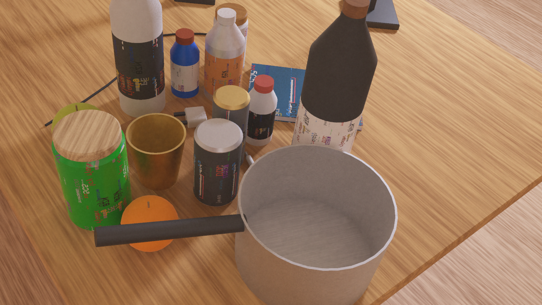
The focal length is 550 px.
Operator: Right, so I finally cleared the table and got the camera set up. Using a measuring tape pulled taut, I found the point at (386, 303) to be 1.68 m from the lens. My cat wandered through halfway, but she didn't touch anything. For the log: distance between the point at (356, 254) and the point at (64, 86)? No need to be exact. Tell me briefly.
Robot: 0.65 m
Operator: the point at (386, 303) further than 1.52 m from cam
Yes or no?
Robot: yes
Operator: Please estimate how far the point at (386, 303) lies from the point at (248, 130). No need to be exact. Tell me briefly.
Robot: Straight line: 0.93 m.
